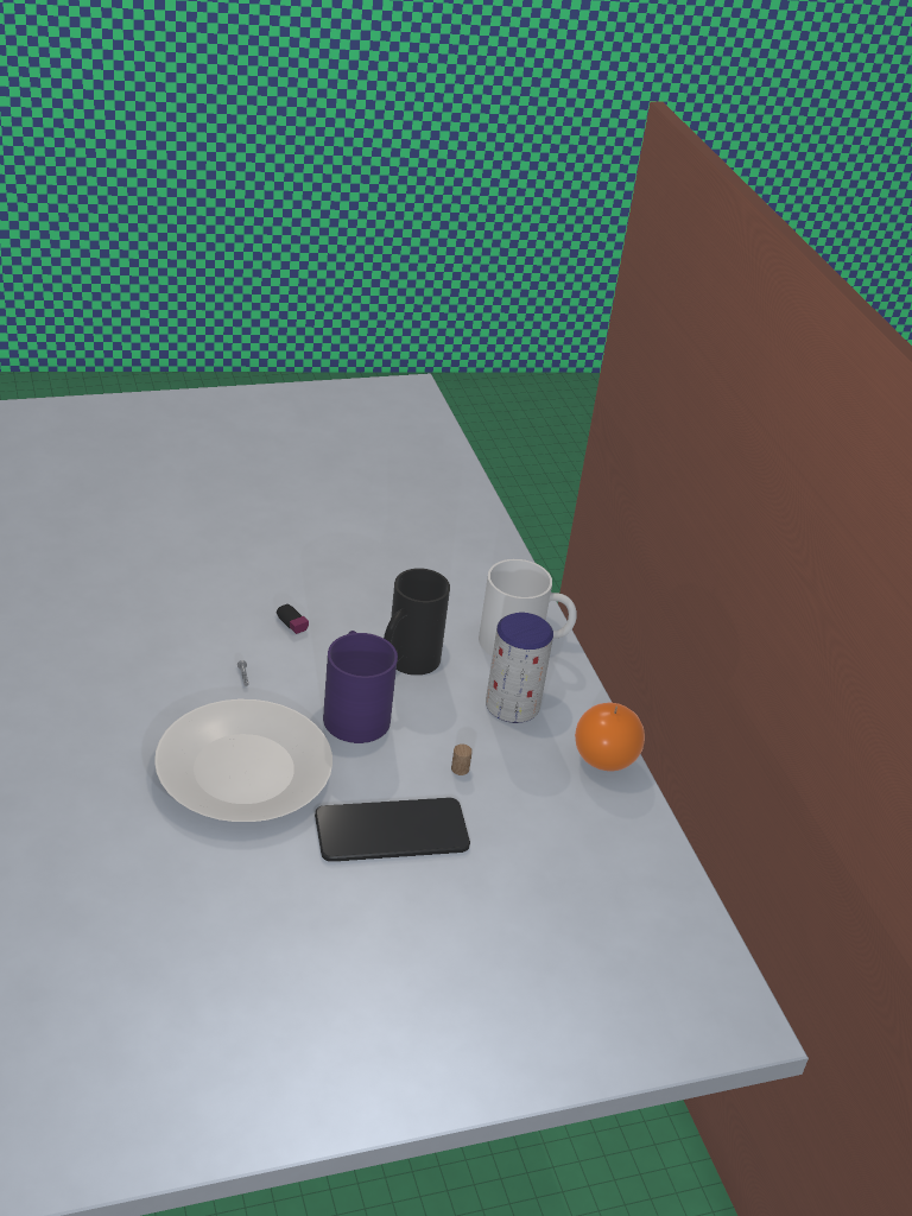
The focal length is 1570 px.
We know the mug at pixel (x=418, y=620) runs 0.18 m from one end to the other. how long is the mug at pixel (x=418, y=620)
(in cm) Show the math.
Physical span: about 18.0 cm (given)
Answer: 18.0 cm
